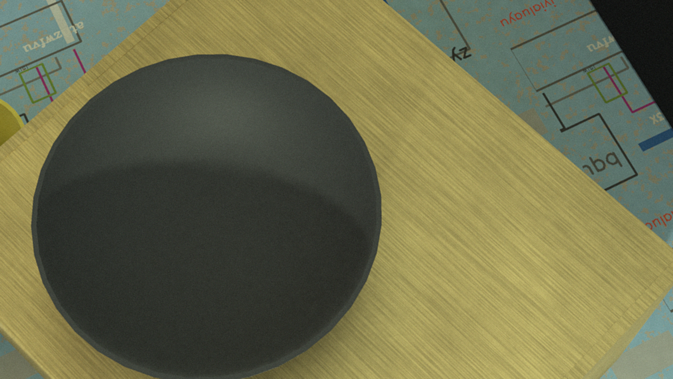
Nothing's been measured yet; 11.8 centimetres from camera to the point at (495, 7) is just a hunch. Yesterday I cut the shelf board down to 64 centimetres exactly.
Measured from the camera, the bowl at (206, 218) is 83.9 centimetres away.
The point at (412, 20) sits 115.6 centimetres from the camera.
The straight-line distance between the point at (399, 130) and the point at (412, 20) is 31.1 centimetres.
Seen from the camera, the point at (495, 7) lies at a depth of 116 centimetres.
